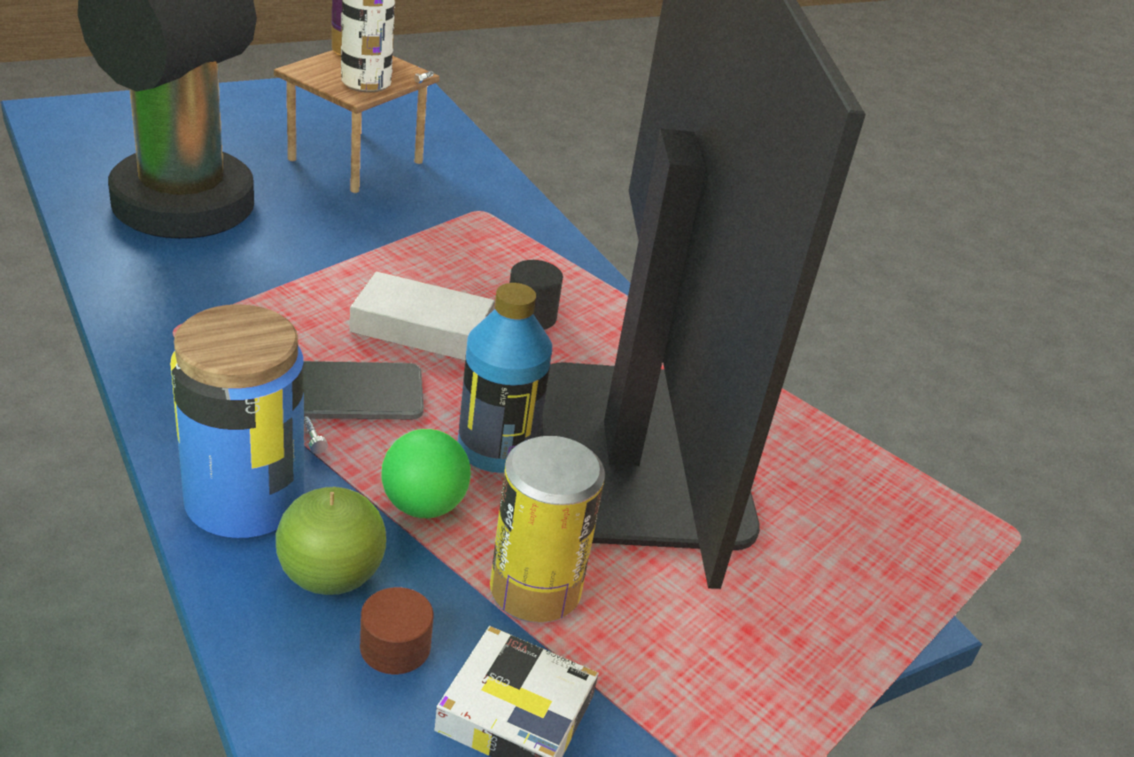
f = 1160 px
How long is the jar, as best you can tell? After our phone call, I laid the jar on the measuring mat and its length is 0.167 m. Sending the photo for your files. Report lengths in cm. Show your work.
Real size = 16.7 cm, as given
There's nothing to calculate: the length is 16.7 cm.
